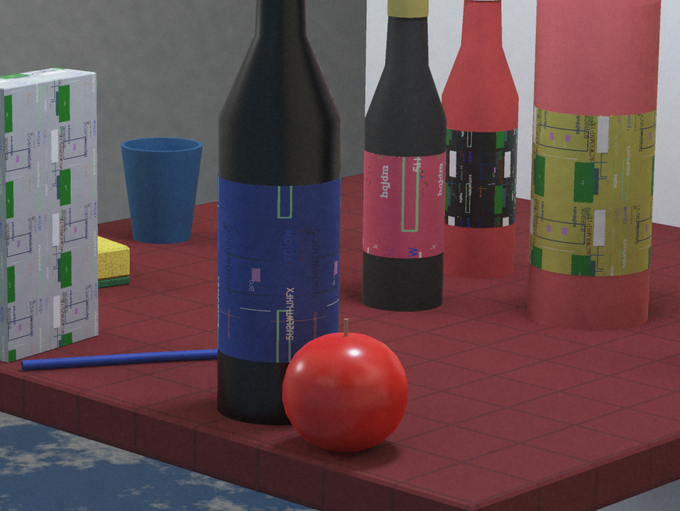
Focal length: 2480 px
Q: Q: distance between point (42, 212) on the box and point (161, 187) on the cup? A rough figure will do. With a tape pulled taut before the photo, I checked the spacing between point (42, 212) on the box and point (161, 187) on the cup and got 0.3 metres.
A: 0.3 metres
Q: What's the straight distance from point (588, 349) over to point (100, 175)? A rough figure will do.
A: 3.1 metres
